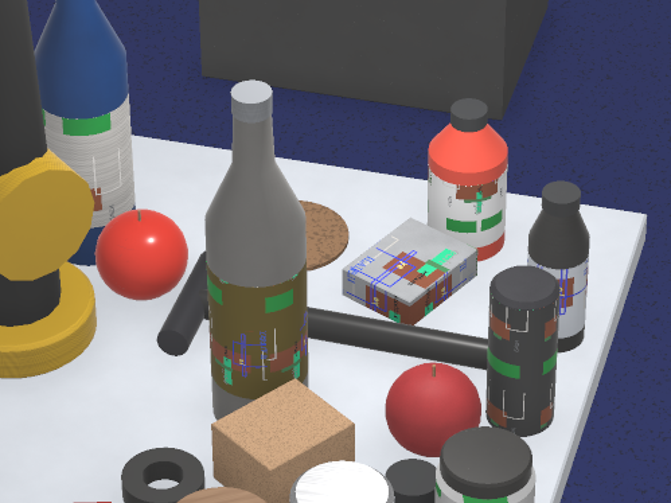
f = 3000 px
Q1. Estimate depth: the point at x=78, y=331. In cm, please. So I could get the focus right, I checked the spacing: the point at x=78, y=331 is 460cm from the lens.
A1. 460cm

